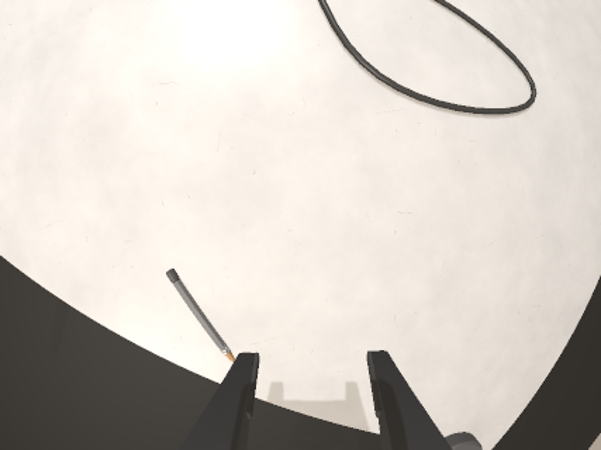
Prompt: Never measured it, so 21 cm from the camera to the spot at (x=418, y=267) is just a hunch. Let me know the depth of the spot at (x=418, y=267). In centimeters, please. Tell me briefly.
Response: Looks like 23 cm.

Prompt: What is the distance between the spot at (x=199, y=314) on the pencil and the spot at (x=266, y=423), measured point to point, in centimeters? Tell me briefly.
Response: My estimate is 138 cm.

